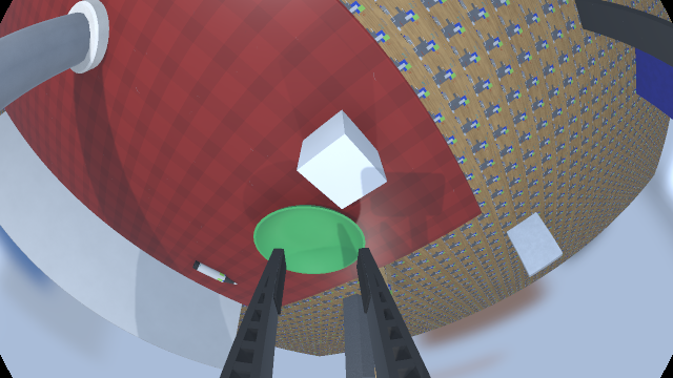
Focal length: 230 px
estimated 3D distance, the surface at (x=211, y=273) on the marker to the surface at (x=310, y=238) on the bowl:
23 centimetres
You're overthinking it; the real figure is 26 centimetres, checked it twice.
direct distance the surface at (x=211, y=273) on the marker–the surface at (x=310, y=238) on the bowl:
26 centimetres
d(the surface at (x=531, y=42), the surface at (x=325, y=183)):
164 centimetres
